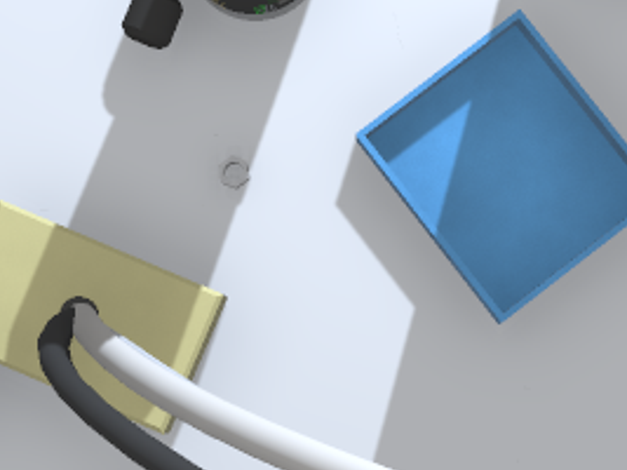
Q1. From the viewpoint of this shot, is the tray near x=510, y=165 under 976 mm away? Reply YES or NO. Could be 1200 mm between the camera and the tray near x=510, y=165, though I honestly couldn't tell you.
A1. YES

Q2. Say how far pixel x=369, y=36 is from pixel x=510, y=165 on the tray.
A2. ~87 mm

